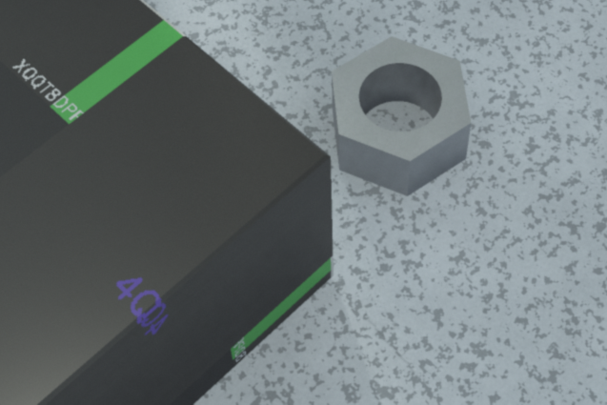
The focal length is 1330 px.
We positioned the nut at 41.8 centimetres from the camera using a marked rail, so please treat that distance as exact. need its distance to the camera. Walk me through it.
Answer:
Depth = 41.8 cm (given)
There's nothing to calculate: the depth is 41.8 cm.
